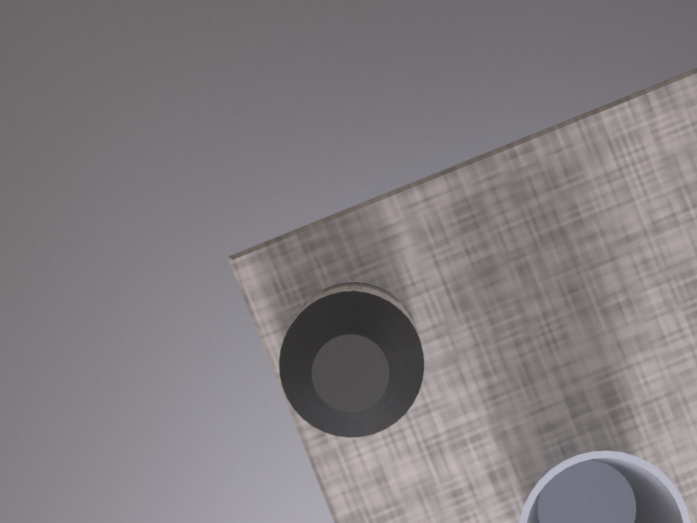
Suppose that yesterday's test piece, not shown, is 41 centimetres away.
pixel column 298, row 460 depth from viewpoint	206.9 centimetres
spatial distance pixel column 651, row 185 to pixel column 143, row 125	75.9 centimetres
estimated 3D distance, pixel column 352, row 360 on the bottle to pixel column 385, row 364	1.3 centimetres
